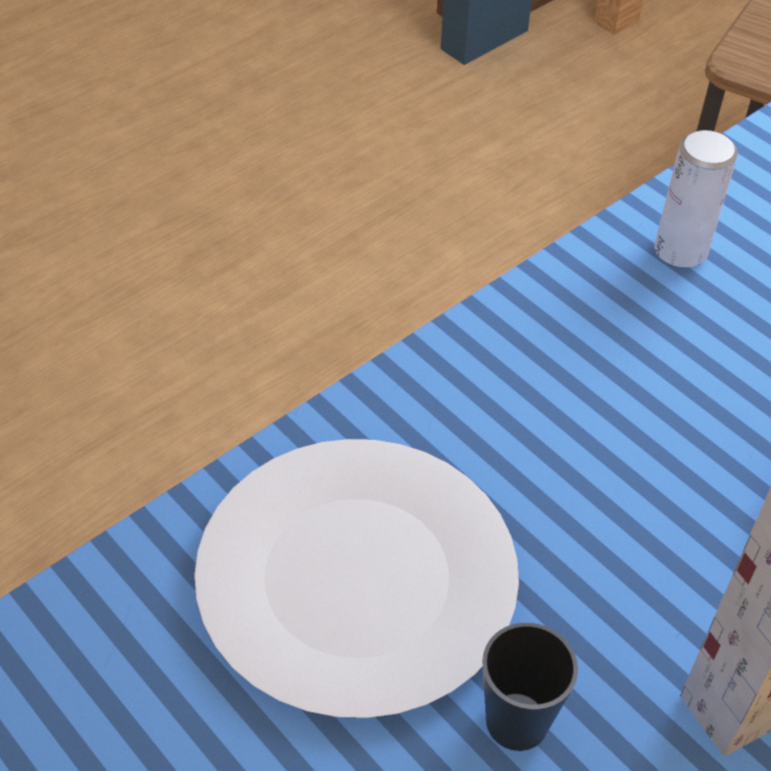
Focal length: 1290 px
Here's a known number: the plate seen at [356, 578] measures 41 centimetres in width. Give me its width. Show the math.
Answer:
Physical size ≈ 41.0 cm, as given
Answer: 41.0 cm
